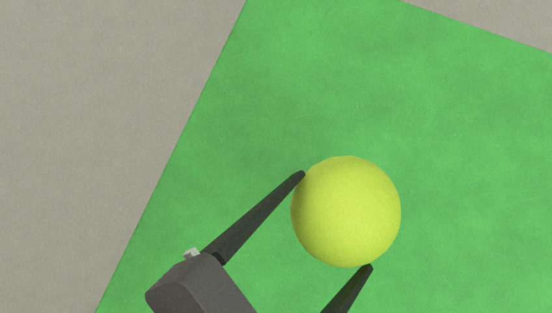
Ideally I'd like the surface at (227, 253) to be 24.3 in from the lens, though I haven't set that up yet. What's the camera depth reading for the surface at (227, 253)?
22.7 in.
